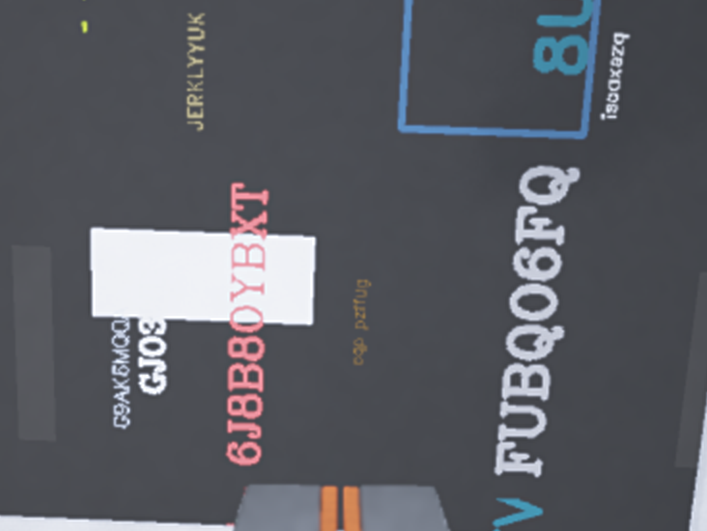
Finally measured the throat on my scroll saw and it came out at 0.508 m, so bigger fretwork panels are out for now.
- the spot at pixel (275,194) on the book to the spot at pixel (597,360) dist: 0.085 m.
